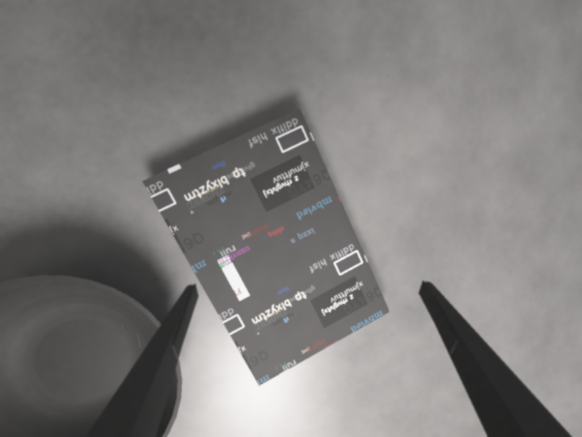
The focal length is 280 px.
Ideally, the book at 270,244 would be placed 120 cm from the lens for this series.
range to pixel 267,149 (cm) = 22
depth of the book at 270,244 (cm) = 22
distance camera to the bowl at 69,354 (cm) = 22
